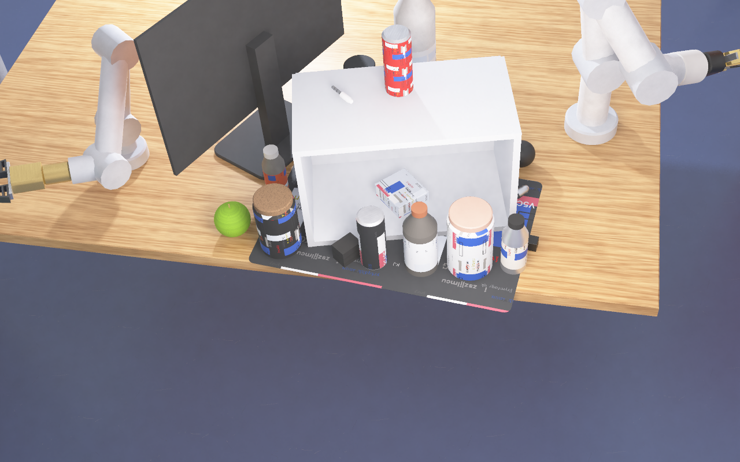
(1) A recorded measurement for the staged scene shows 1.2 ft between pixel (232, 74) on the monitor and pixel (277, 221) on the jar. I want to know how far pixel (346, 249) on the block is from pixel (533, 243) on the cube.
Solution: 1.3 ft
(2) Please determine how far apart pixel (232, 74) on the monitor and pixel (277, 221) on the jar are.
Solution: 1.2 ft
